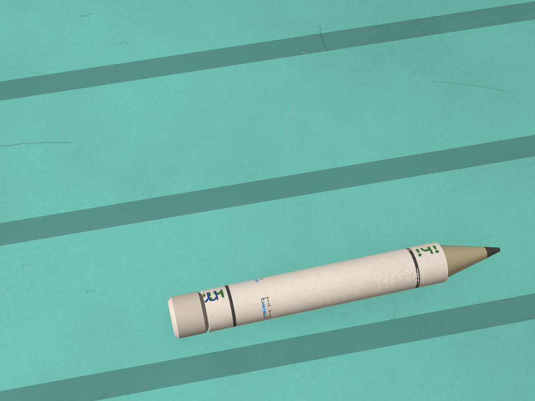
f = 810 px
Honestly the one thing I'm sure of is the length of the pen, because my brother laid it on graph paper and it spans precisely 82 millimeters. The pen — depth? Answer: ~188 millimeters
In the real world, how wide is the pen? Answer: ~10 millimeters
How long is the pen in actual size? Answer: 82 millimeters
